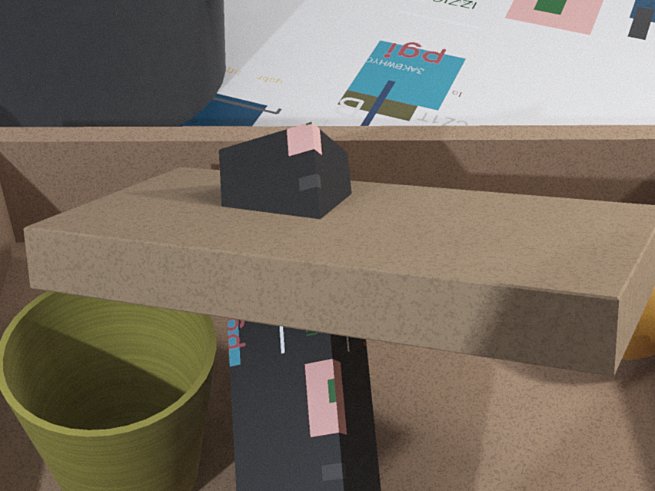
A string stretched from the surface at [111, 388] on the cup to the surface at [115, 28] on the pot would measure 9.1 in.
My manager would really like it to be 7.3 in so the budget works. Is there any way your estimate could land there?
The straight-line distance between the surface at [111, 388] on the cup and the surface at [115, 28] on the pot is 9.1 in.
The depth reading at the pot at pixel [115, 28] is 23.5 in.
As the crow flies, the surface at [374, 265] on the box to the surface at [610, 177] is 9.9 in.
